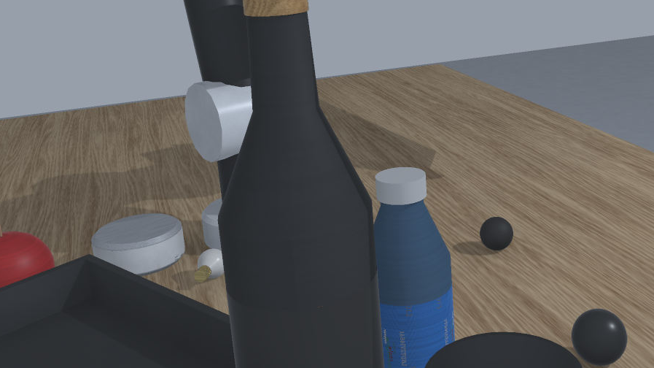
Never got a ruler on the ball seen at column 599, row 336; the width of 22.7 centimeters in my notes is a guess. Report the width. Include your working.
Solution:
Depth: about 56.4 cm
Endpoints: (571, 337), (626, 337)
Apparent size = 626 - 571 = 55 px
Focal length: about 790 px
Real size = depth * apparent size / focal length = 56.4 * 55 / 790 = 3.9 cm
